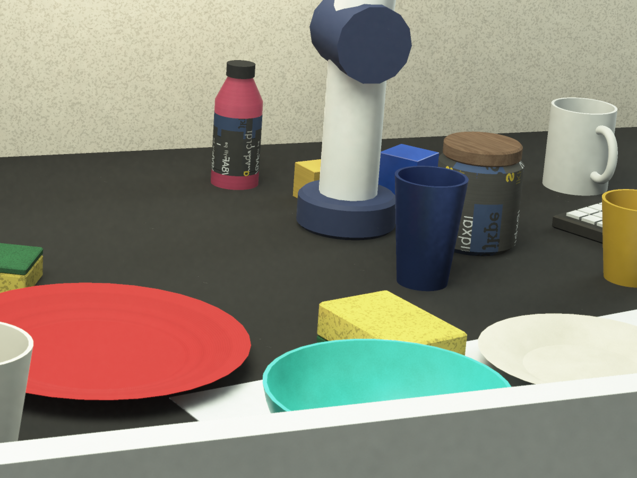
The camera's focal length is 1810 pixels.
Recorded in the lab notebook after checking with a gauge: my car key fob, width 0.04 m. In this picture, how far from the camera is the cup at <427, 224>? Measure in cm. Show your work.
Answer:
True span ≈ 5.7 cm
Edges: (395, 228), (458, 228)
Span in pixels = 458 - 395 = 63 px
Depth = focal length × true span / span in pixels = 1810 × 5.7 / 63 = 163.8 cm
